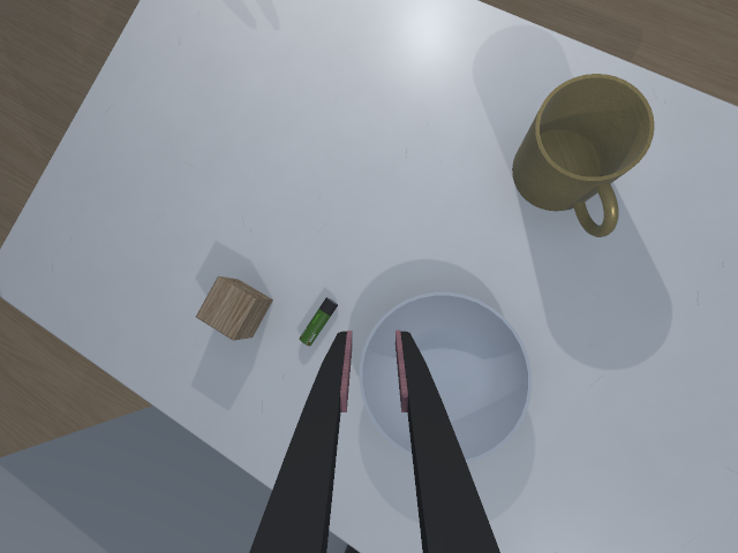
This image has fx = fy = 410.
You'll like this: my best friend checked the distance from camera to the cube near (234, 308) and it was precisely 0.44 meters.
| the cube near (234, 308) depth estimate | 0.44 meters |
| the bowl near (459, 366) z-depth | 0.44 meters |
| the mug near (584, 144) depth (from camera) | 0.44 meters |
